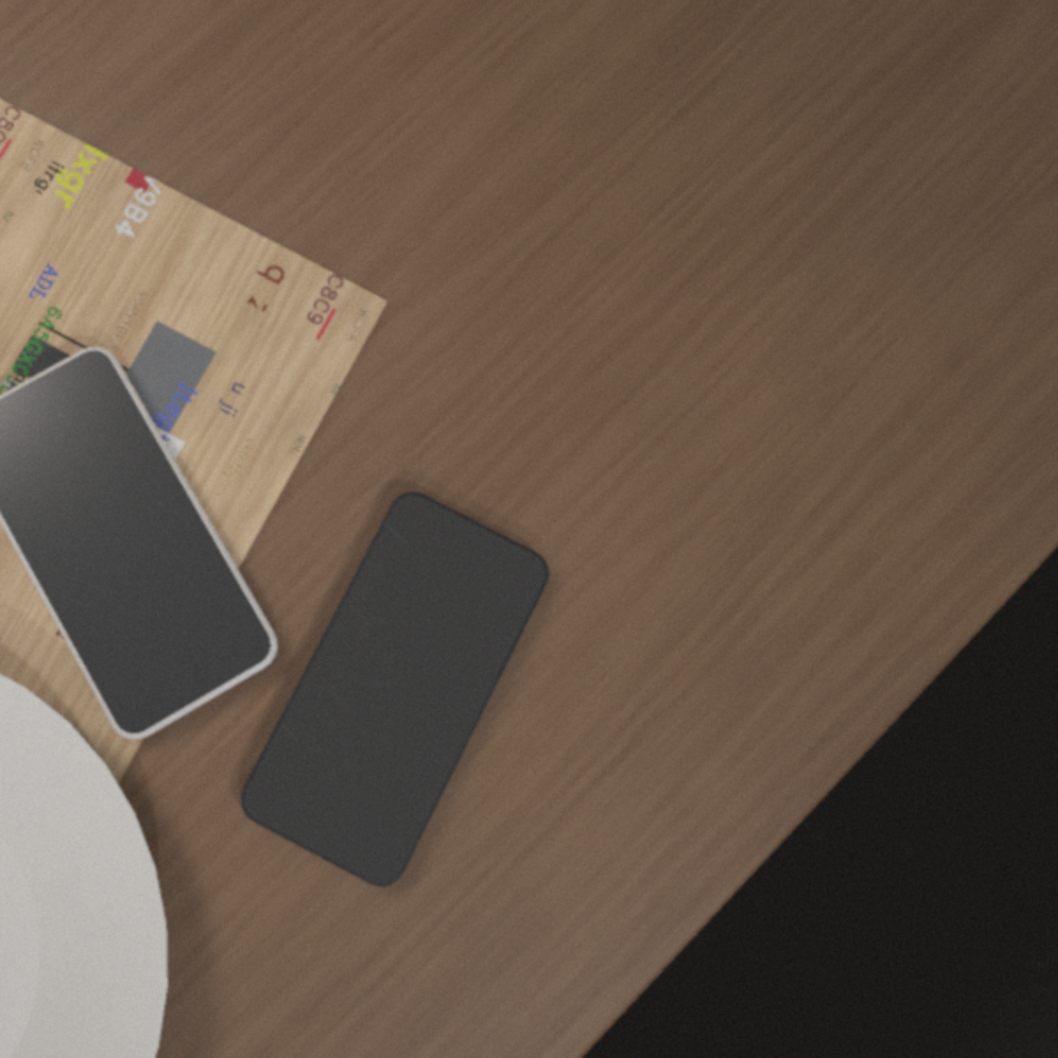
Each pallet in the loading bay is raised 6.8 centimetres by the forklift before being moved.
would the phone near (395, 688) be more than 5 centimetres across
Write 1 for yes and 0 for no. 1
